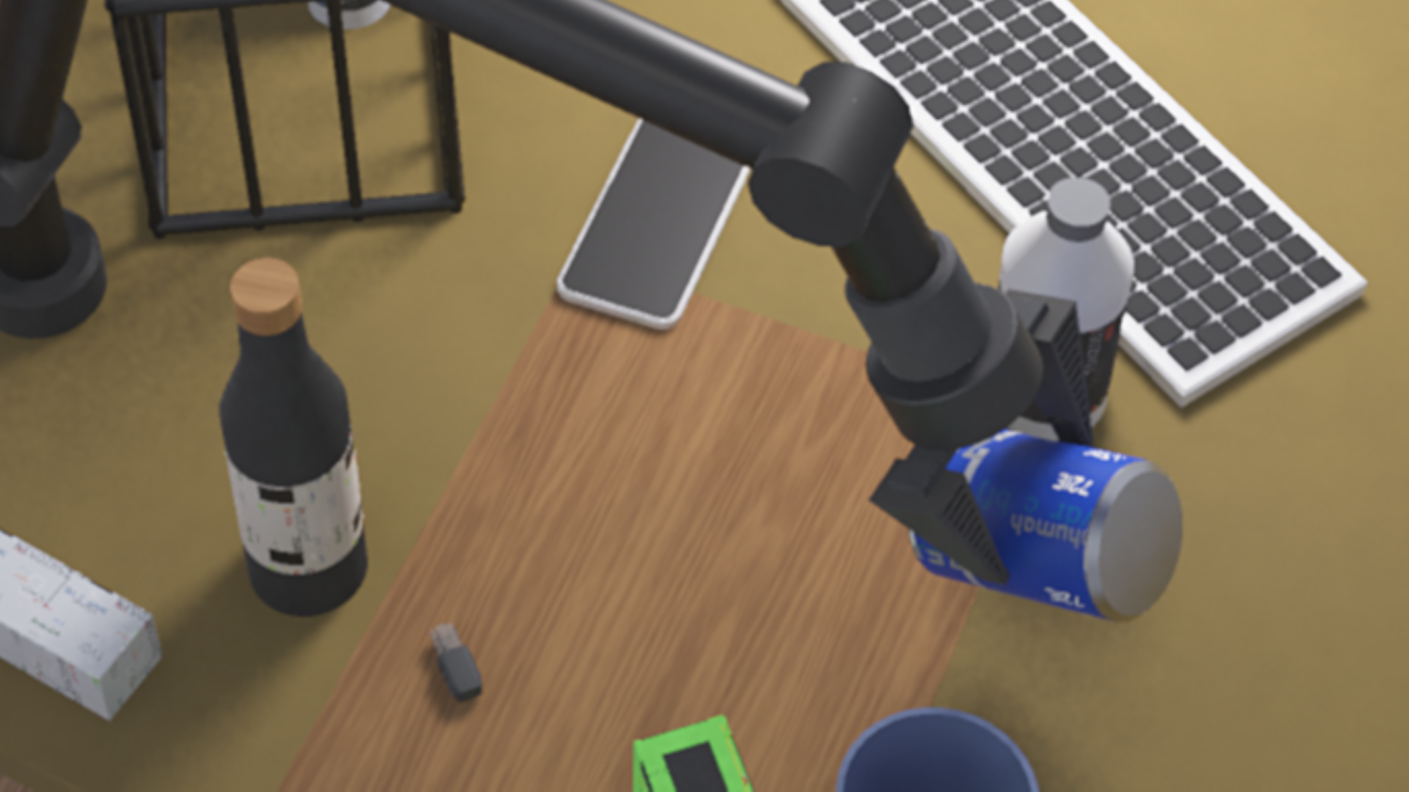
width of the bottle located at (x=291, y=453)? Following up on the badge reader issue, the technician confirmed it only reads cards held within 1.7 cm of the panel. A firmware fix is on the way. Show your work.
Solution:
Distance: about 139.2 cm
Edges: (226, 446), (350, 428)
Size in the image = sqrt((350 - 226)^2 + (446 - 428)^2) = 125 px
Focal length: about 3010 px
Actual size = distance * size in the image / focal length = 139.2 * 125 / 3010 = 5.8 cm
